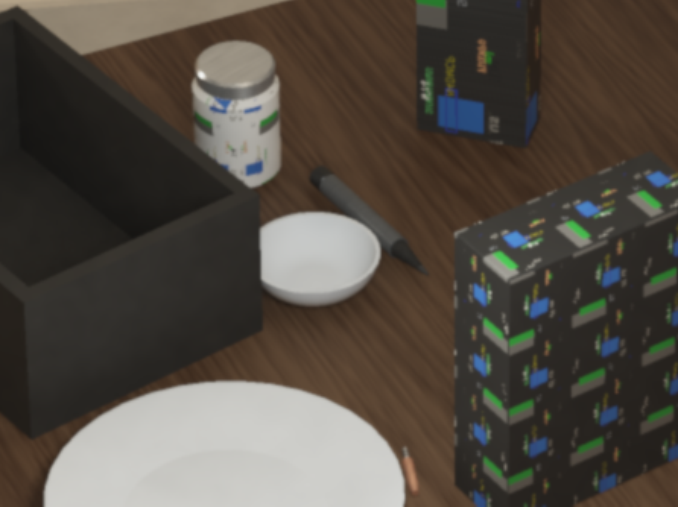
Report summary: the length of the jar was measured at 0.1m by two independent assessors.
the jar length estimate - 0.1m
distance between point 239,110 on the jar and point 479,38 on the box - 0.2m
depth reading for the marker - 4.1m
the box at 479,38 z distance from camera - 4.1m
